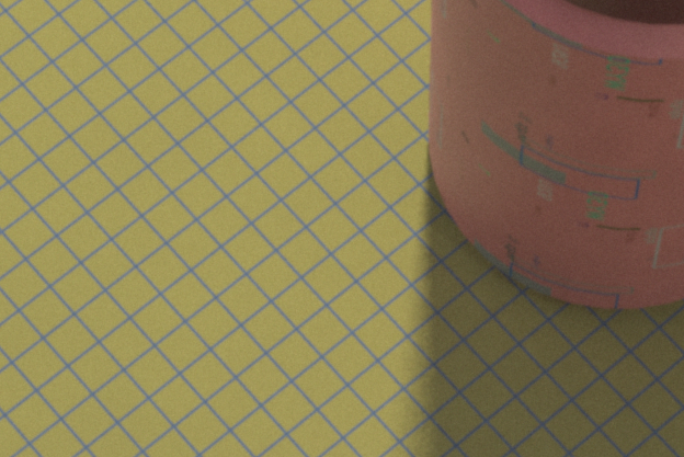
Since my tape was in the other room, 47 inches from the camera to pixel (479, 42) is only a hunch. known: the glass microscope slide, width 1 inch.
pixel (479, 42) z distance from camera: 23 inches
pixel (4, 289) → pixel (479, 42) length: 6 inches
